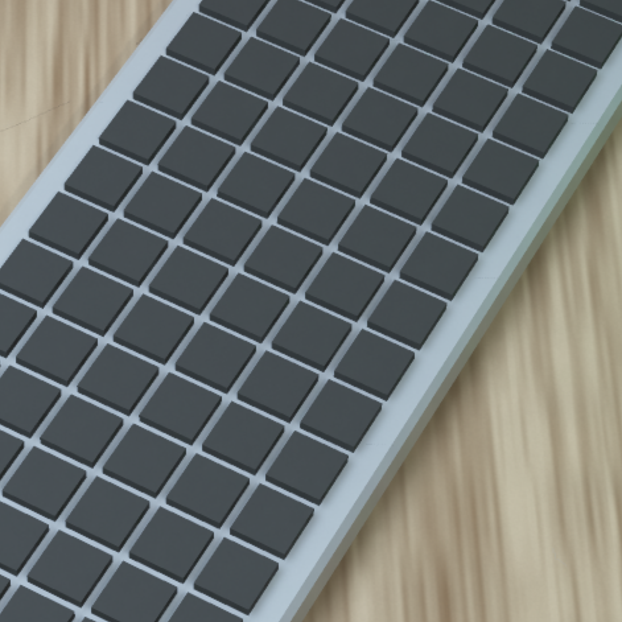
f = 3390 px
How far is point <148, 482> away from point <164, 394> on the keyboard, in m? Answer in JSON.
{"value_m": 0.028}
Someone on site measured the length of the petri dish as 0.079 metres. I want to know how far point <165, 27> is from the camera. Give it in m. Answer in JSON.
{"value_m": 0.977}
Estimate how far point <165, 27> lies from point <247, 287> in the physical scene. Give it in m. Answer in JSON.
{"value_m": 0.099}
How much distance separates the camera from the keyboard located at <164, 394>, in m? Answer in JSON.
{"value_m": 0.897}
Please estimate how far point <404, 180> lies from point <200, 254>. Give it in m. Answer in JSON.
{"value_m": 0.062}
